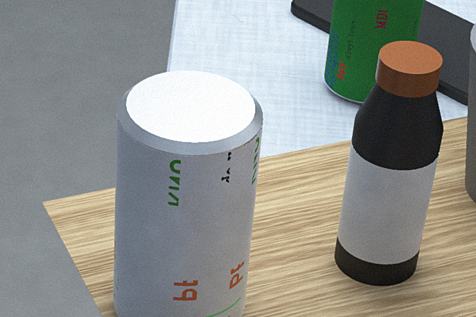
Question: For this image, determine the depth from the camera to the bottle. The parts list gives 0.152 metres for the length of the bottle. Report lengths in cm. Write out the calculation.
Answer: Physical size = 15.2 cm (given)
Opposite edges: (372, 285), (412, 41)
Size in the image = √((412 − 372)² + (285 − 41)²) = 247 px
Focal length ≈ 1390 px
Depth = focal length × physical size ÷ size in the image = 1390 × 15.2 ÷ 247 = 85.5 cm
